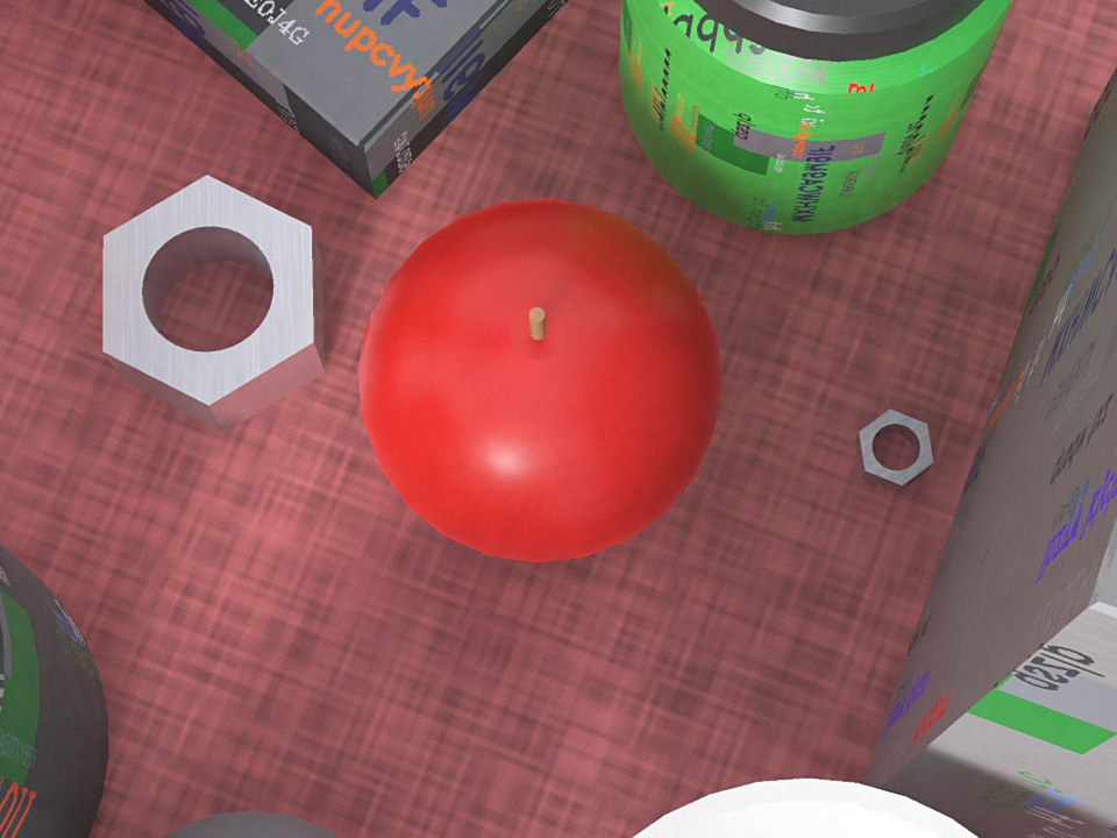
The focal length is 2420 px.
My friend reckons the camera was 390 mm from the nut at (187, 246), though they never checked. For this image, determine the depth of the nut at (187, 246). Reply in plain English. Somewhere near 454 mm.
